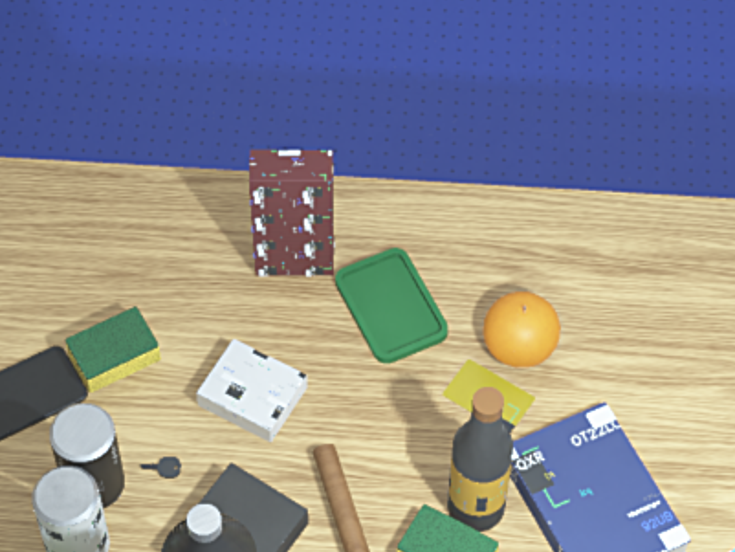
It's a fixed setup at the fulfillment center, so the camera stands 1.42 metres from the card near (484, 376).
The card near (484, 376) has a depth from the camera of 1.42 metres.
